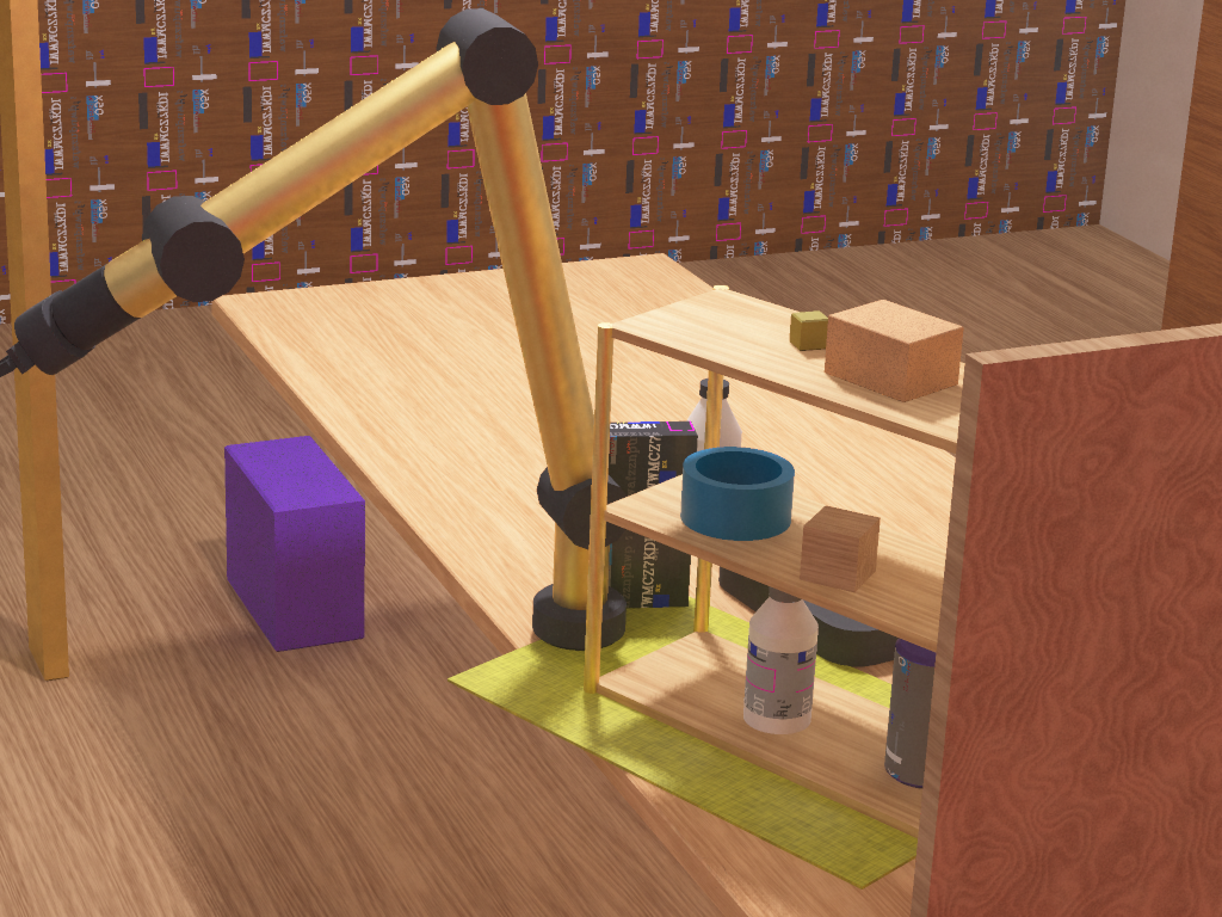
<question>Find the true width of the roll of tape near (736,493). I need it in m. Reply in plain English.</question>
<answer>Measured across, the roll of tape near (736,493) comes to 0.09 m.</answer>
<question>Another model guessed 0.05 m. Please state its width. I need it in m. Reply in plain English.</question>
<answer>The span of the roll of tape near (736,493) from edge to edge is 0.09 m.</answer>
